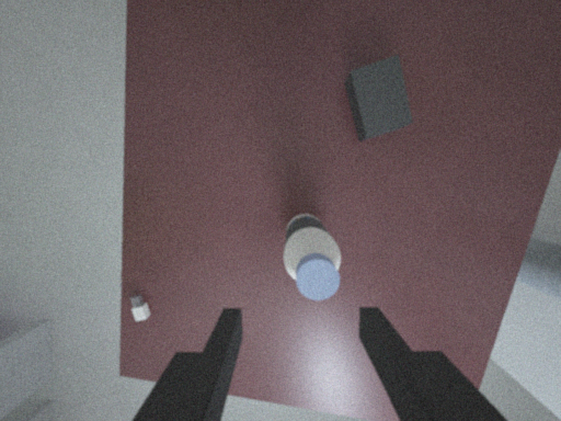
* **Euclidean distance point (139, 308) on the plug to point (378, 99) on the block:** 0.407 m
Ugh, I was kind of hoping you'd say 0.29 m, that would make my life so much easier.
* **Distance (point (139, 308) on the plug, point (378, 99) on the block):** 0.407 m
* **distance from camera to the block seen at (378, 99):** 0.216 m
